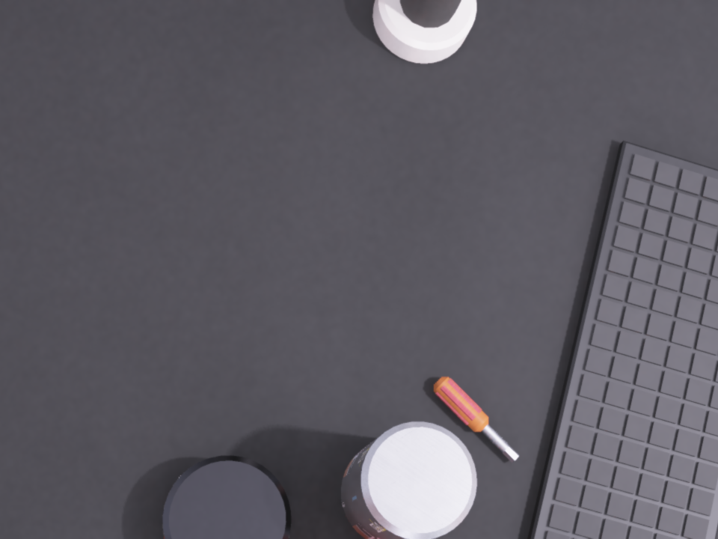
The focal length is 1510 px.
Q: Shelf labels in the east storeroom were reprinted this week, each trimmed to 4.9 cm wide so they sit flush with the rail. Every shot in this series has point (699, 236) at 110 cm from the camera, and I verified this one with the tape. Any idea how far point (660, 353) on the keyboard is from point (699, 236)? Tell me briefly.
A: Between point (660, 353) on the keyboard and point (699, 236), the distance is 9.4 cm.
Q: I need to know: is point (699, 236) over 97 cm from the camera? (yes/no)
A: Yes.
